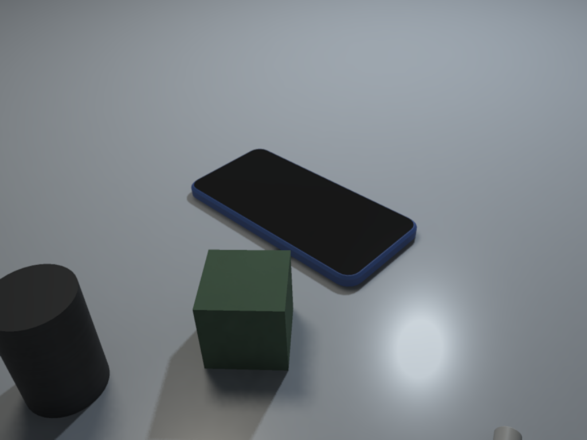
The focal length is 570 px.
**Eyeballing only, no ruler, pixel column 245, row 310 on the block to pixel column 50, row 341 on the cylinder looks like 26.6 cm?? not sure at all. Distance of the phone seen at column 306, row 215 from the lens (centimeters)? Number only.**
35.1

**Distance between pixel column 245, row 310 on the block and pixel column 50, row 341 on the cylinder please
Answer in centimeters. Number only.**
7.9

